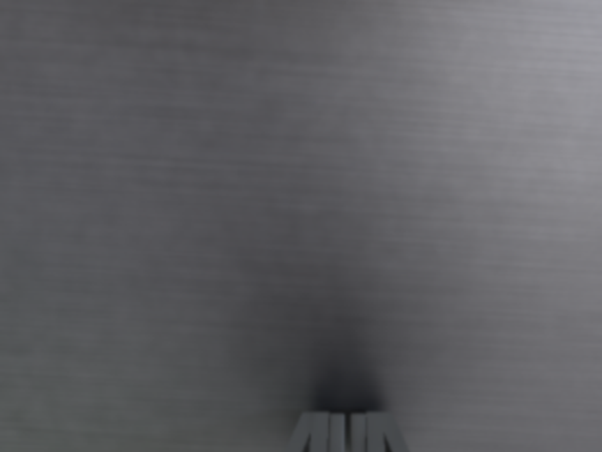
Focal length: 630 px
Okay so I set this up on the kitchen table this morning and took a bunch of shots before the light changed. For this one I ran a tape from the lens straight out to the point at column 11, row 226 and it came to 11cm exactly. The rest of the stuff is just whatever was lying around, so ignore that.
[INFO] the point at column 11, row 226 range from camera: 11cm
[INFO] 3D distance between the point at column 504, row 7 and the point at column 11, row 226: 9cm
